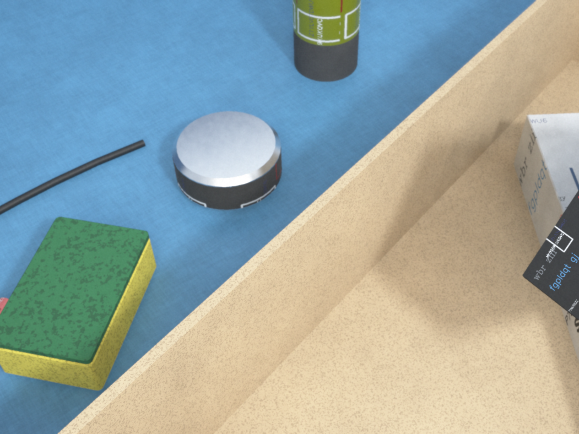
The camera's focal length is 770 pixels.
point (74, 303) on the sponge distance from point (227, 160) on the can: 162 mm
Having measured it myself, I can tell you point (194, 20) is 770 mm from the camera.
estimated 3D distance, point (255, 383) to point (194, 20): 420 mm
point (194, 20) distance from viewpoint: 770 mm
